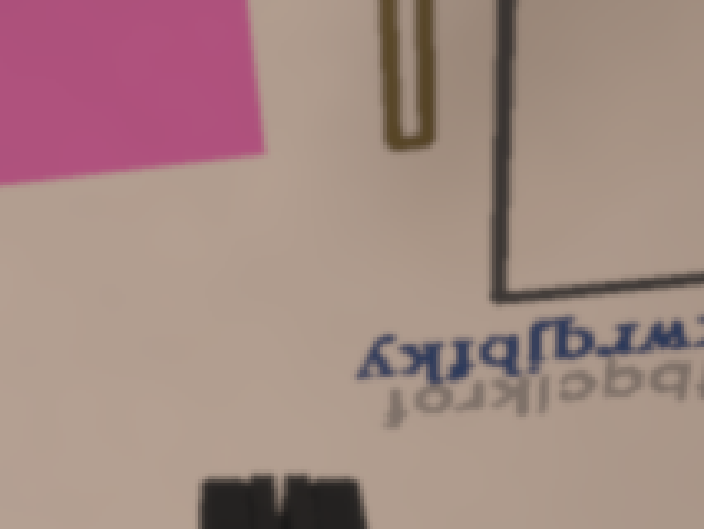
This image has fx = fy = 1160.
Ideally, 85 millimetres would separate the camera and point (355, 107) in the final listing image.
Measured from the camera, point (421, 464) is 126 millimetres away.
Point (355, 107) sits 99 millimetres from the camera.
